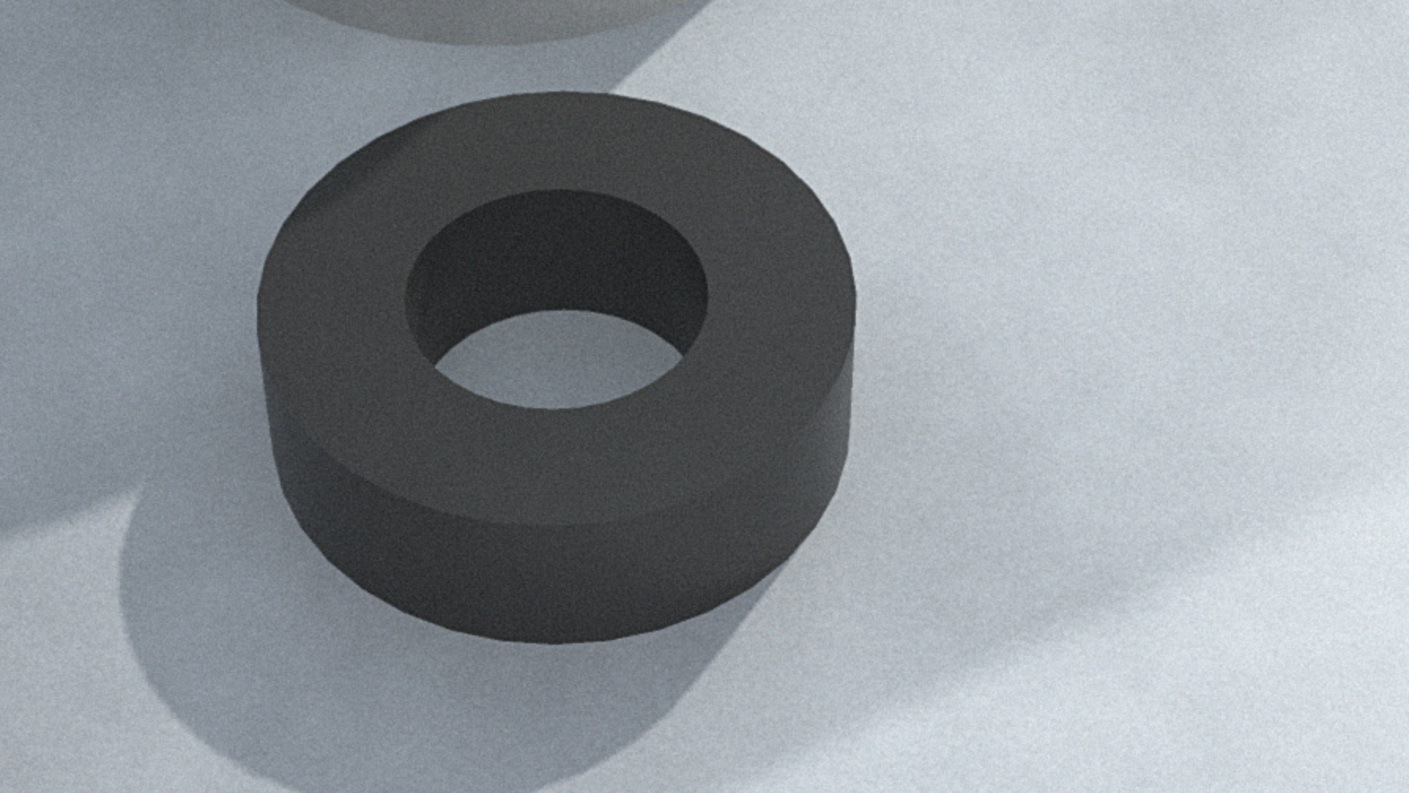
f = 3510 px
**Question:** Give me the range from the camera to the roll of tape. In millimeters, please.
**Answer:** Depth: 351 millimeters.

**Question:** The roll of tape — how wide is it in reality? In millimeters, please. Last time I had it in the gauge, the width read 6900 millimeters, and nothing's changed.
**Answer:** That 6900 millimeters doesn't fit this picture. I'd estimate 61 millimeters.

